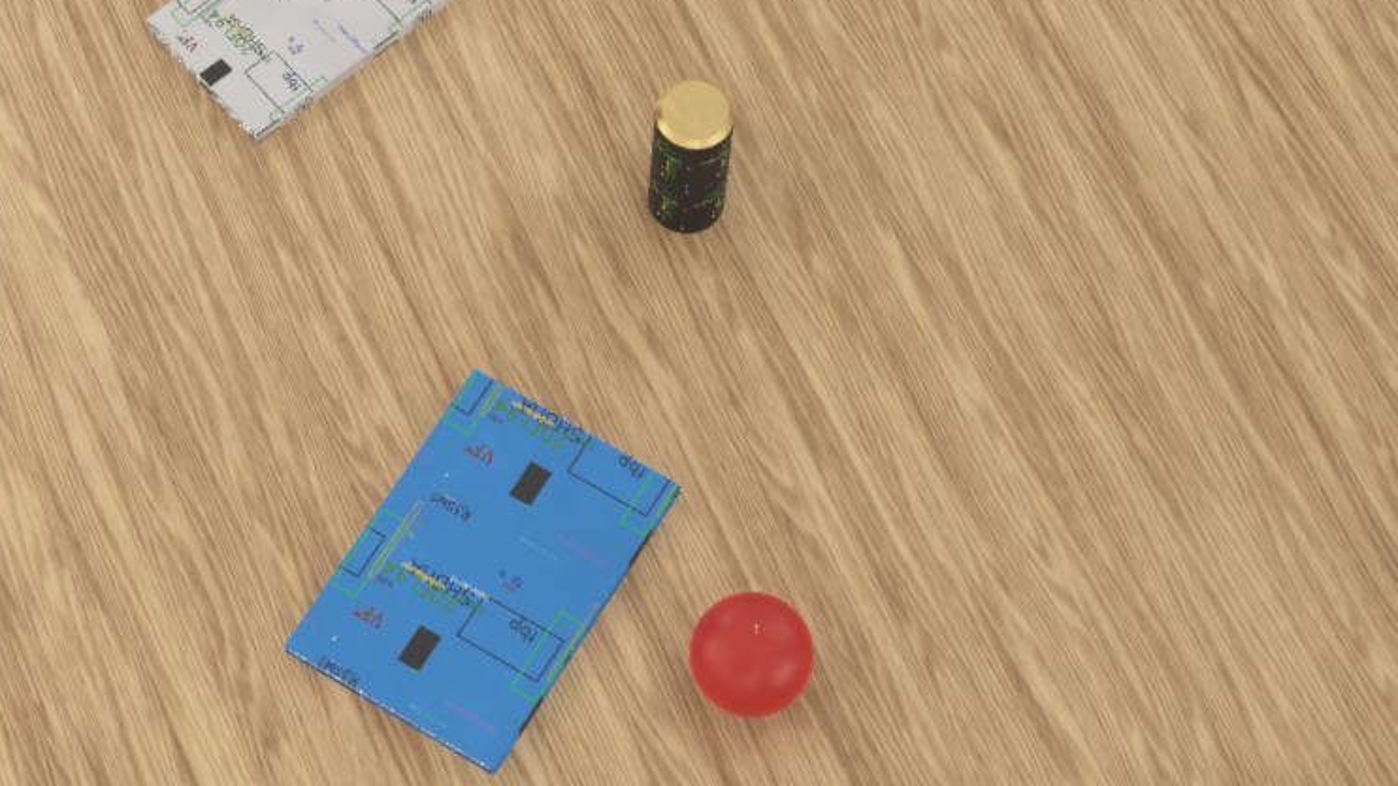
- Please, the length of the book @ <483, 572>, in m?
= 0.24
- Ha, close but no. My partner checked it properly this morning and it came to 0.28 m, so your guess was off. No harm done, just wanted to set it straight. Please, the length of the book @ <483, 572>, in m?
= 0.28
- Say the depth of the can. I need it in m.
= 3.8
